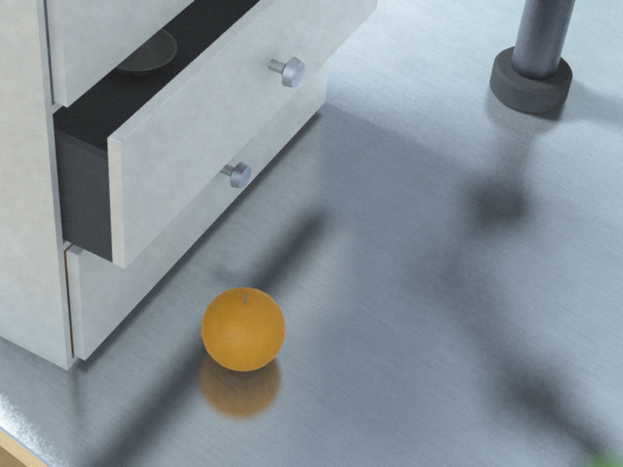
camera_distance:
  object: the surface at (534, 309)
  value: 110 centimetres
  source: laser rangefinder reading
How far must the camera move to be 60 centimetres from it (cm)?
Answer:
50 centimetres
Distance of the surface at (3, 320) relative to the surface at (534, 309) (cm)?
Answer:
45.1 centimetres
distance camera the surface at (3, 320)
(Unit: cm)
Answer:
101.4 centimetres
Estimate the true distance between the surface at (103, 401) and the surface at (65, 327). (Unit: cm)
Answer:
6.6 centimetres
